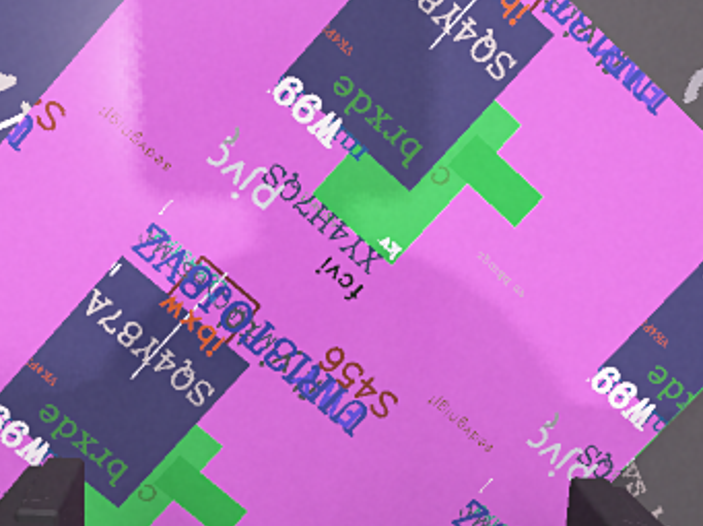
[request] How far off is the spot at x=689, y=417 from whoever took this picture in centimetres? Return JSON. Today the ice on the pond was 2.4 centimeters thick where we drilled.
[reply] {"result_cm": 19.9}
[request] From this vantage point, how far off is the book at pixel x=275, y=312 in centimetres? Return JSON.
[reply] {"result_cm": 15.5}
